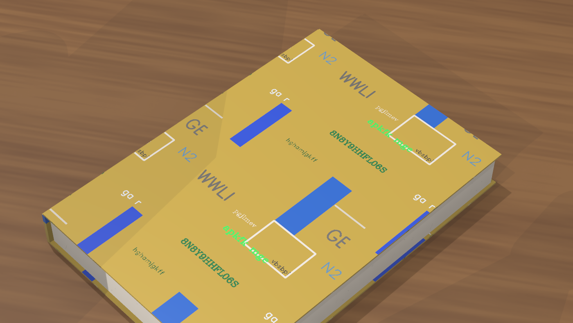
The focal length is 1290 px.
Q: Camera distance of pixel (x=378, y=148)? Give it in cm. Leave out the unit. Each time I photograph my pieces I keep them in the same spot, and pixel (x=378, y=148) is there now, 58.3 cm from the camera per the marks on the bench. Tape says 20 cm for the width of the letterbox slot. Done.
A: 58.3
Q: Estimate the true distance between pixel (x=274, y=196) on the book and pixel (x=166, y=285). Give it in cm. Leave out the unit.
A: 6.6
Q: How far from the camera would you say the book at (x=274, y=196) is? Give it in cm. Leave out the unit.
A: 56.3
